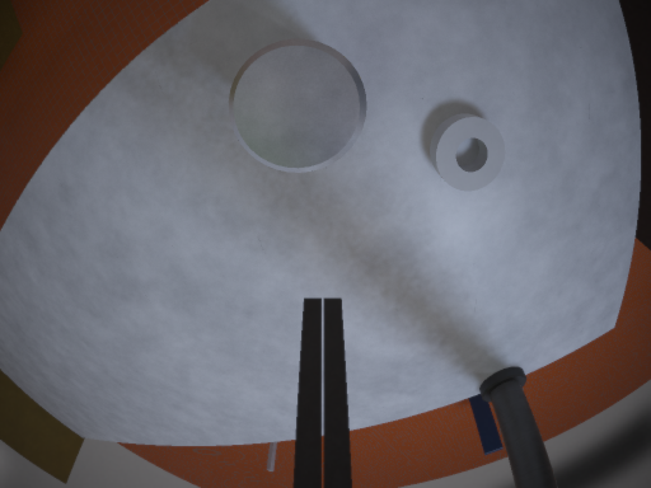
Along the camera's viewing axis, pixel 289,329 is 388 mm out.
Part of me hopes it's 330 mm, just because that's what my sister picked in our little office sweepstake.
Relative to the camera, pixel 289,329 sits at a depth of 388 mm.
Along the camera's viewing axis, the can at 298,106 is 147 mm out.
